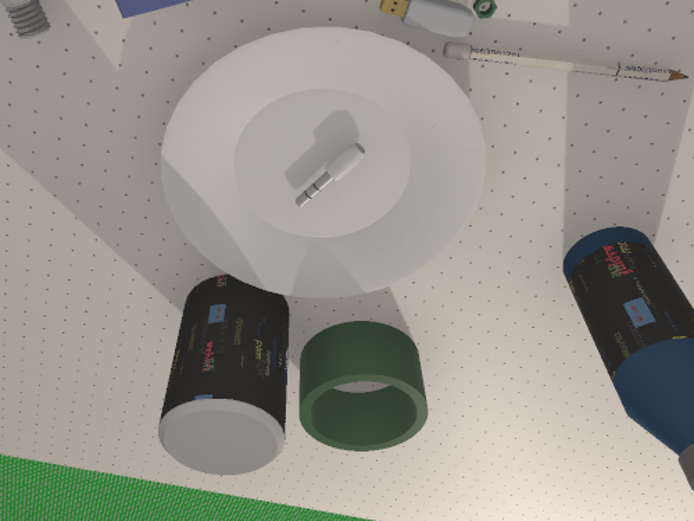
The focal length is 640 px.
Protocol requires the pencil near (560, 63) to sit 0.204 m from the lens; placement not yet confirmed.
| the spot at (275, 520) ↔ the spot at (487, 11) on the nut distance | 1.984 m. |
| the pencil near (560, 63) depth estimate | 0.335 m. |
